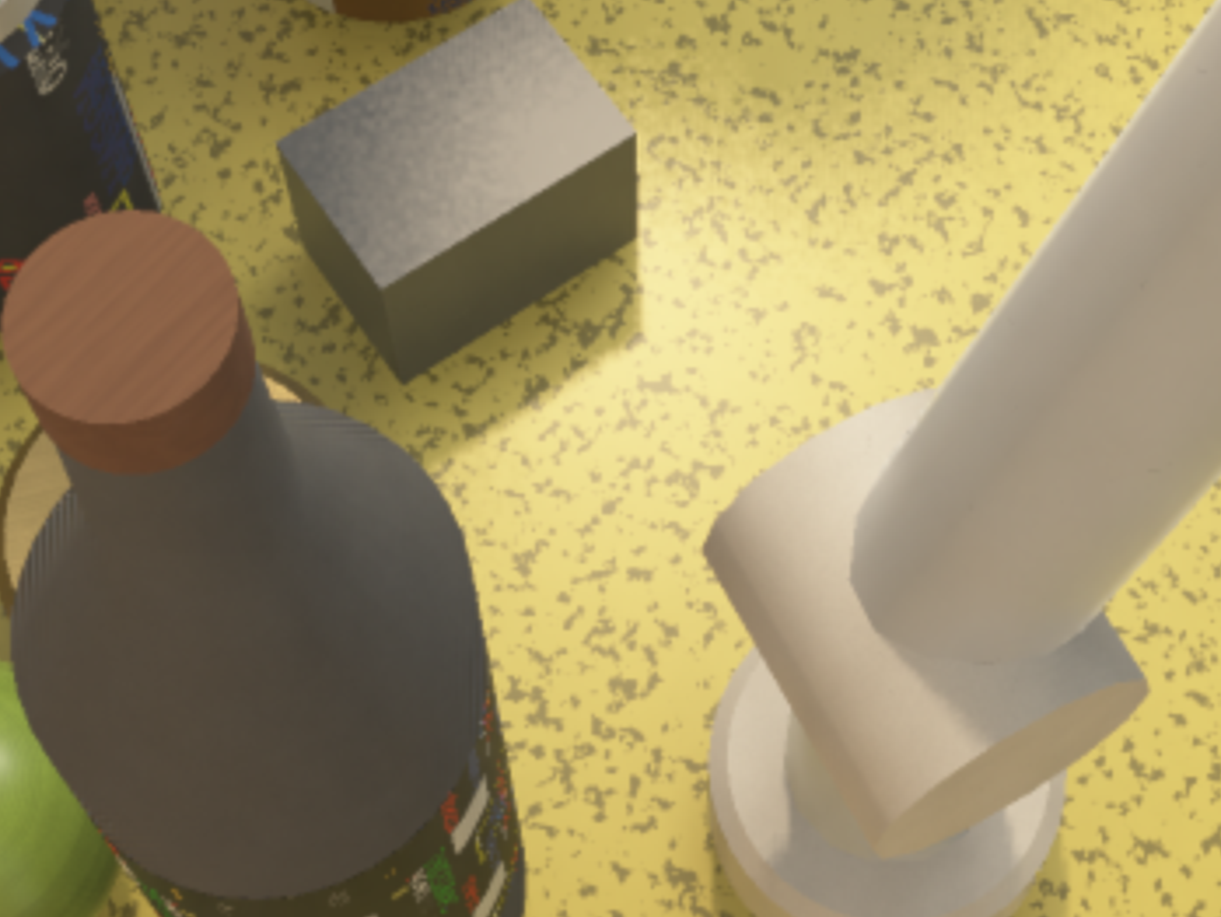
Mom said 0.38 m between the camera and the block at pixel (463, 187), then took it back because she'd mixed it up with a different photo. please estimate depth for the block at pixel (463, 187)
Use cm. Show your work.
Physical size: about 8.2 cm
Endpoints: (323, 274), (608, 95)
Size in the image = sqrt((608 - 323)^2 + (274 - 95)^2) = 337 px
Focal length: about 2720 px
Depth = focal length * physical size / size in the image = 2720 * 8.2 / 337 = 66.2 cm
